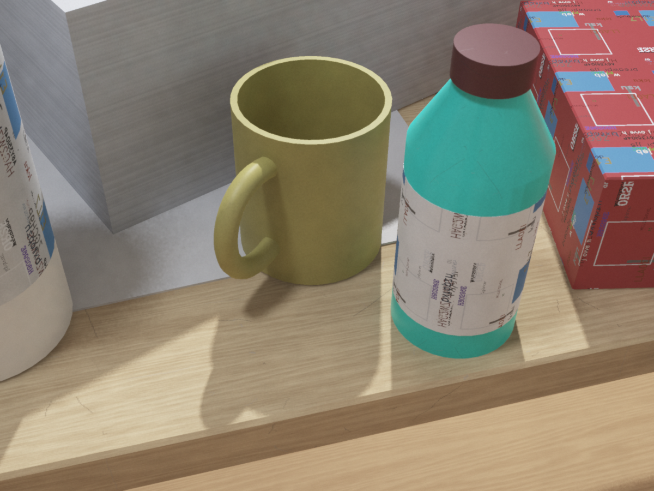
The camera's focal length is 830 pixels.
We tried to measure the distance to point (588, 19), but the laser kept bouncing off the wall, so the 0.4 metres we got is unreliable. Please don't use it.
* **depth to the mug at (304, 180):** 0.349 metres
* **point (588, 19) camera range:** 0.45 metres
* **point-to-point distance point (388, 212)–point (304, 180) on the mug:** 0.092 metres
